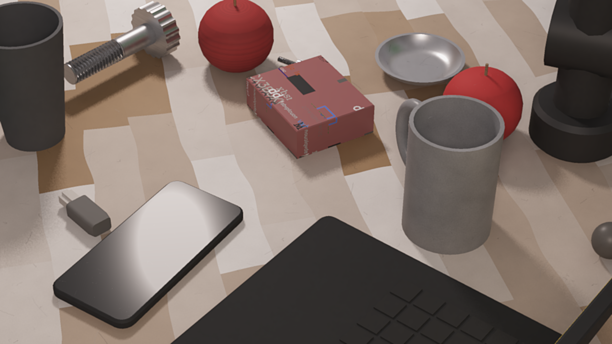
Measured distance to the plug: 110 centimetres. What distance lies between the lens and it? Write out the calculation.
Distance from the camera ~ 110.0 cm (given)
There's nothing to calculate: the depth is 110.0 cm.
